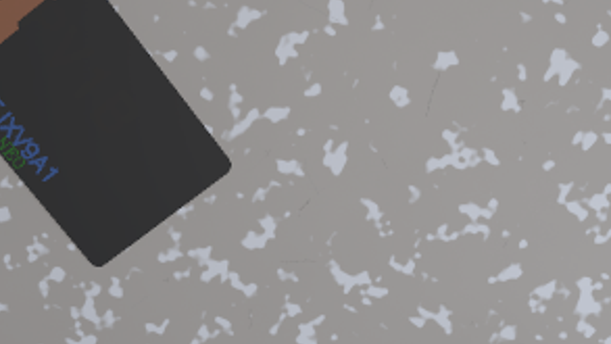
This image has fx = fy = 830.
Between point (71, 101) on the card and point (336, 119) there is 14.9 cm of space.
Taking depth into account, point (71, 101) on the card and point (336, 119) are 14.9 cm apart.
